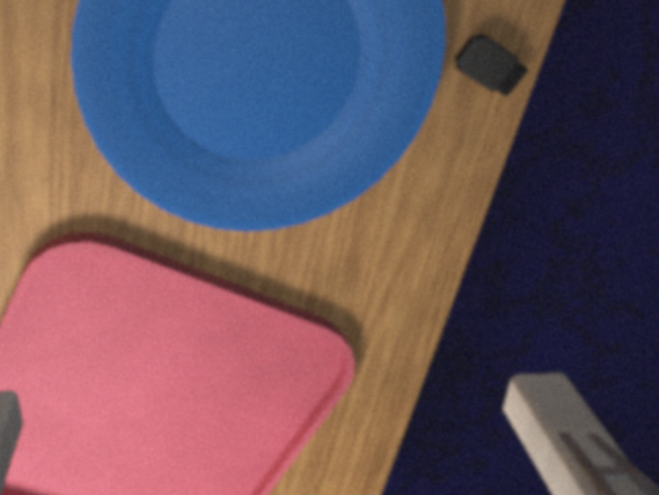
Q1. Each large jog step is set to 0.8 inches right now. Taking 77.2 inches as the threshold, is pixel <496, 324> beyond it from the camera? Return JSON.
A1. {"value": false}

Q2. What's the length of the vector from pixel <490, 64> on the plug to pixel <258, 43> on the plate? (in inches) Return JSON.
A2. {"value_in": 5.7}

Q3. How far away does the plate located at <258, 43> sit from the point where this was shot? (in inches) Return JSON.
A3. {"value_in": 15.4}

